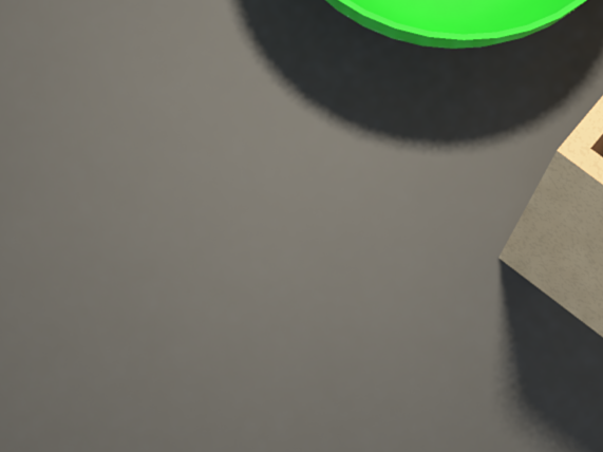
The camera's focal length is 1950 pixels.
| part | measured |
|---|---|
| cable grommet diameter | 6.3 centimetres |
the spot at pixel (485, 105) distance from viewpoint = 97.3 centimetres
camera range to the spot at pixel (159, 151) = 94.3 centimetres
